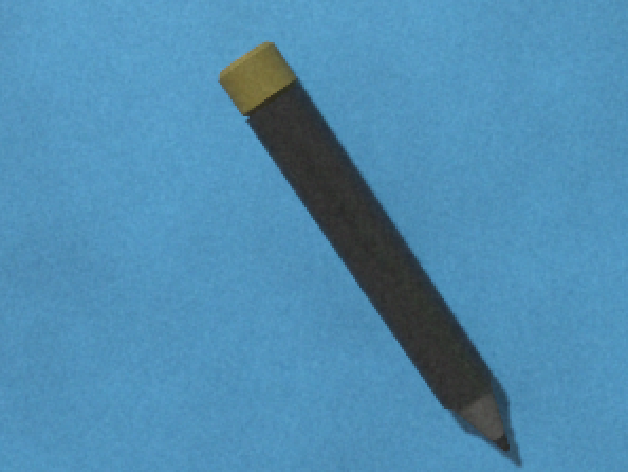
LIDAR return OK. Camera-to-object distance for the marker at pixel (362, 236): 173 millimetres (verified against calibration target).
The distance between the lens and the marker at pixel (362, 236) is 173 millimetres.
